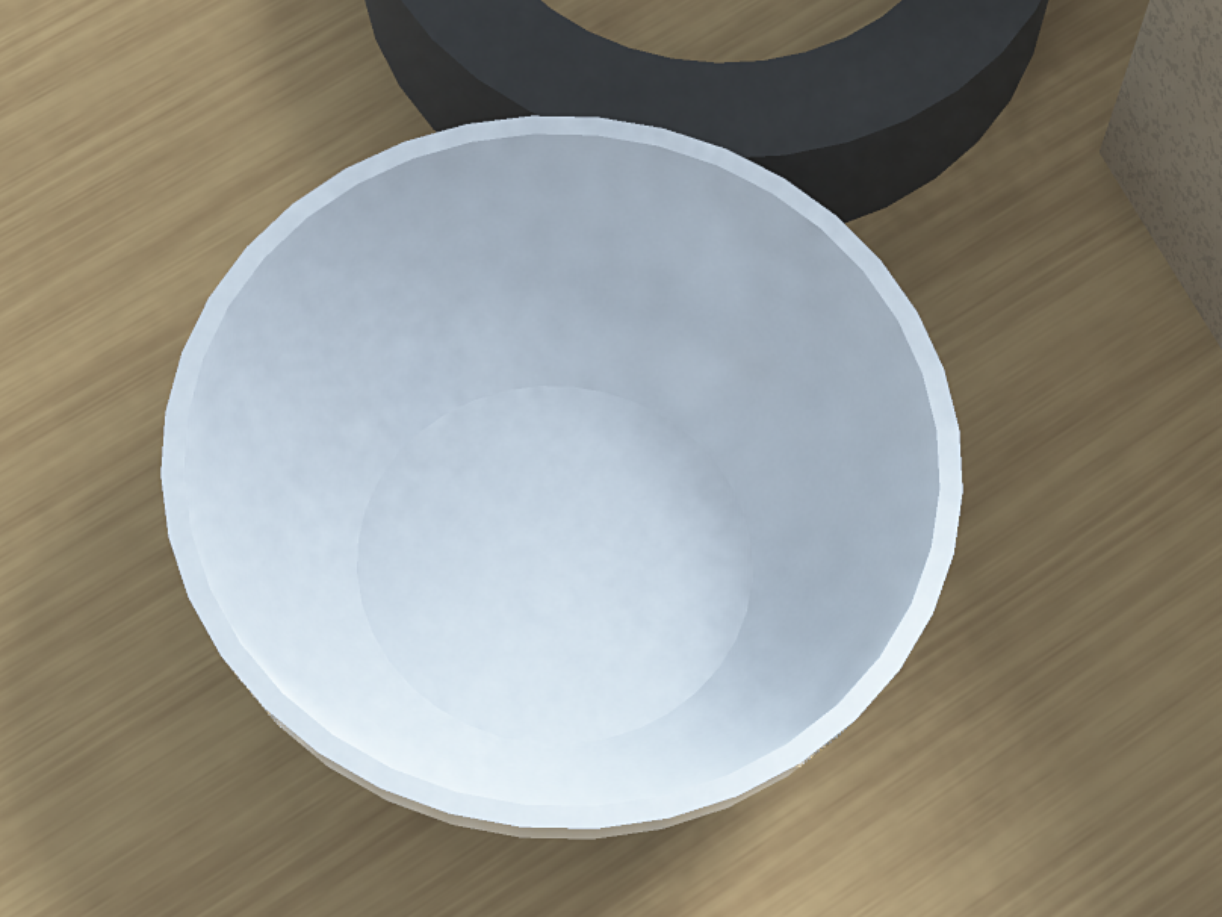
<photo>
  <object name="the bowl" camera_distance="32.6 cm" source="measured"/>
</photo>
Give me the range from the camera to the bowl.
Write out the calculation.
Depth = 32.6 cm (your figure)
There's nothing to calculate: the depth is 32.6 cm.
